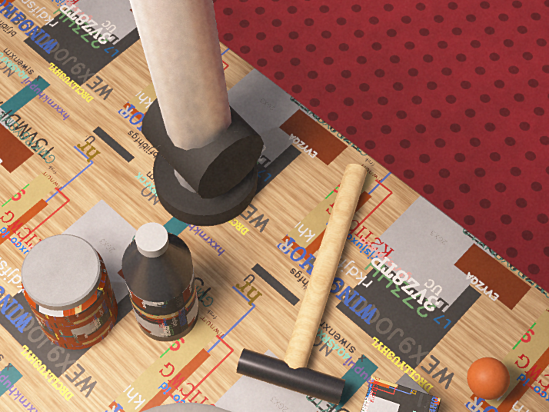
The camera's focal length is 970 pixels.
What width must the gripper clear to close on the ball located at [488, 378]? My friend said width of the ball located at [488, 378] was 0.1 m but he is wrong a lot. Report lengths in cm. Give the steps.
Depth ≈ 98.3 cm
Endpoints: (467, 378), (509, 378)
Size in the image = 509 − 467 = 42 px
True size = depth × size in the image / focal length = 98.3 × 42 / 970 = 4.3 cm
